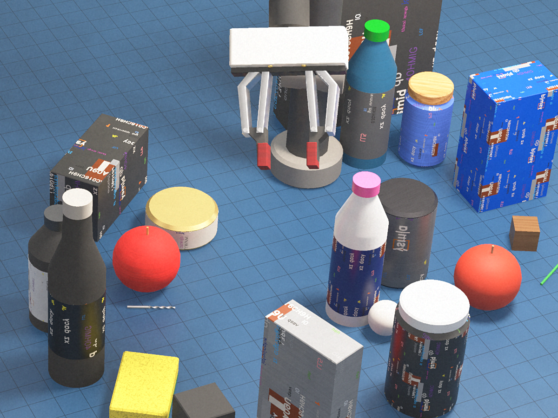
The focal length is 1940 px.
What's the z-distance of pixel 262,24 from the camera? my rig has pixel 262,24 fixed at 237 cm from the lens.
237 cm
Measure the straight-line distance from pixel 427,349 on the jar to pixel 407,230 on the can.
approx. 19 cm
